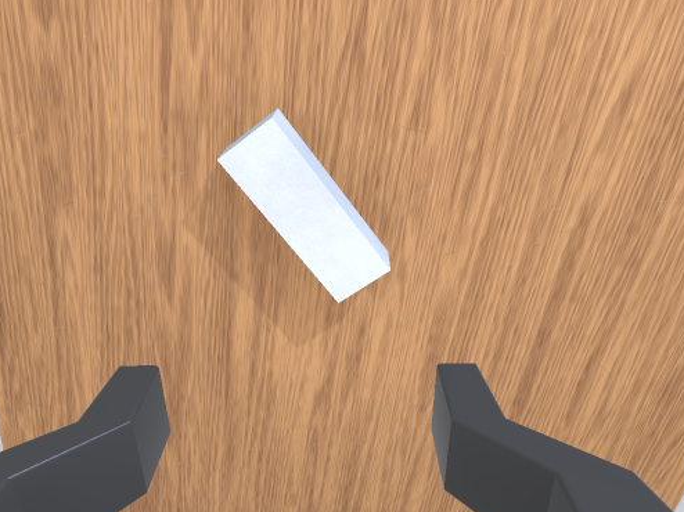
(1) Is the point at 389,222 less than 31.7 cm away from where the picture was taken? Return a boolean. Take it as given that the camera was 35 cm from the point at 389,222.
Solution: false
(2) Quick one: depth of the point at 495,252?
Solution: 35.8 cm
